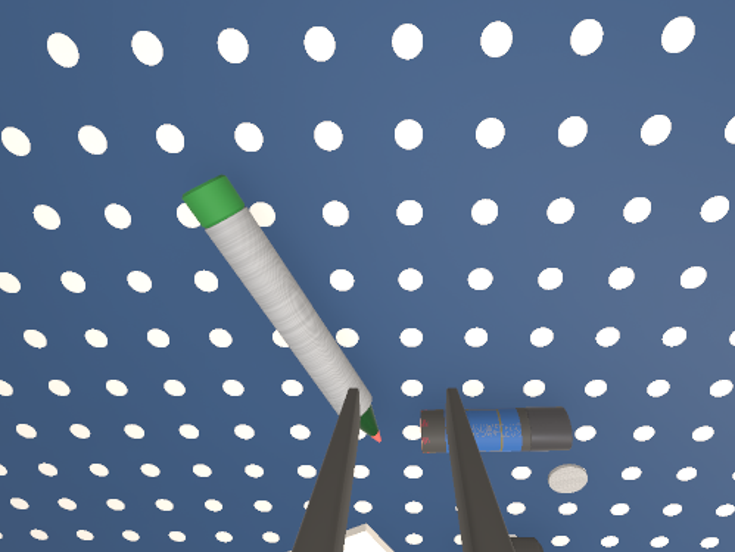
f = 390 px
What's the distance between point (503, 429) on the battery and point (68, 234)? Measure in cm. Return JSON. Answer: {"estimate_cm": 19.4}
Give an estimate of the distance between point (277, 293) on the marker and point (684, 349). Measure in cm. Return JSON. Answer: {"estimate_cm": 17.1}
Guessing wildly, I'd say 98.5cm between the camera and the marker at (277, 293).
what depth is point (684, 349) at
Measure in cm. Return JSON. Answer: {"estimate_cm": 15.7}
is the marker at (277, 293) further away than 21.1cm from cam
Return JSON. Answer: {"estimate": false}
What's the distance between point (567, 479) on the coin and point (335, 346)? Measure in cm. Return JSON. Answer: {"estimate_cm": 14.1}
